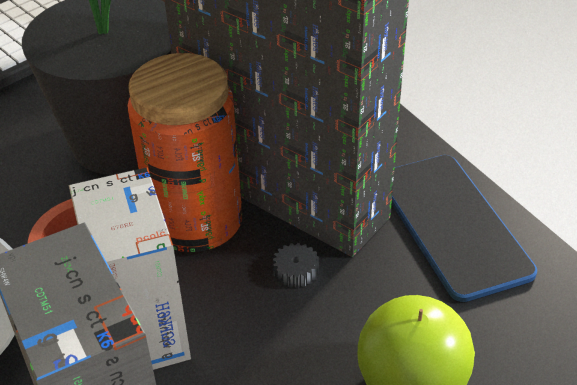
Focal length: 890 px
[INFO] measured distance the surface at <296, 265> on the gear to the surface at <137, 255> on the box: 17.3 centimetres
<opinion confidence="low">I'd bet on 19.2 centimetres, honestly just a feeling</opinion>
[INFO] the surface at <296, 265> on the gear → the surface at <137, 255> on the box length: 17.3 centimetres
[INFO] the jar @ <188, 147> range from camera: 65.6 centimetres
